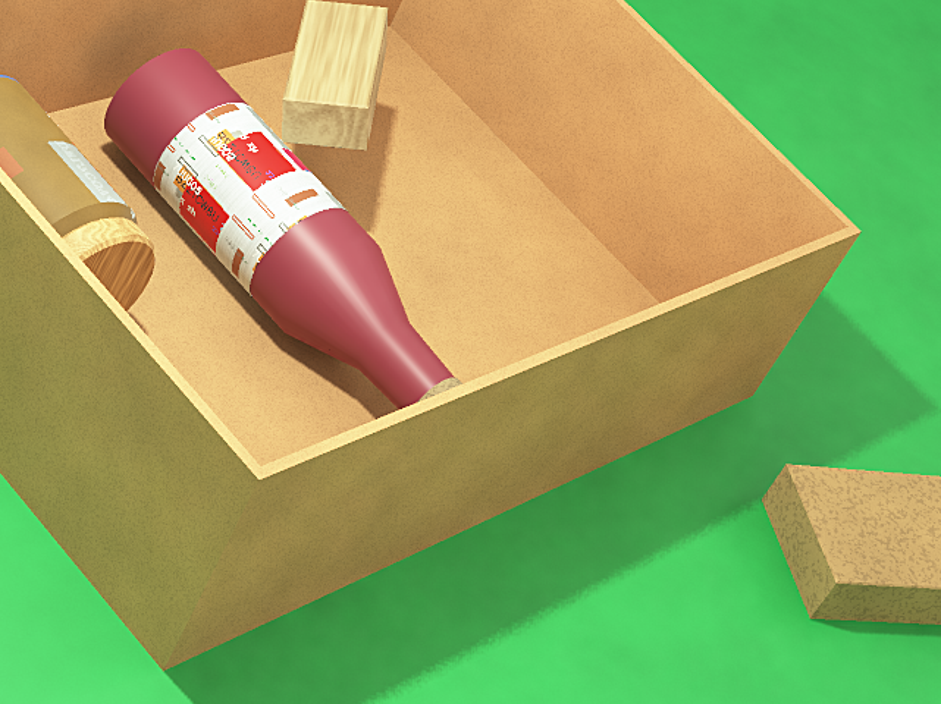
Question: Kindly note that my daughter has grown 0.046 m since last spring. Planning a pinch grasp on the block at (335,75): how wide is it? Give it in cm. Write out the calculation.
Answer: Distance from the camera ≈ 124.4 cm
Edge pixels: (290, 66), (380, 83)
Size in the image = sqrt((380 - 290)^2 + (83 - 66)^2) = 92 px
Focal length ≈ 2600 px
Physical size = distance from the camera * size in the image / focal length = 124.4 * 92 / 2600 = 4.4 cm
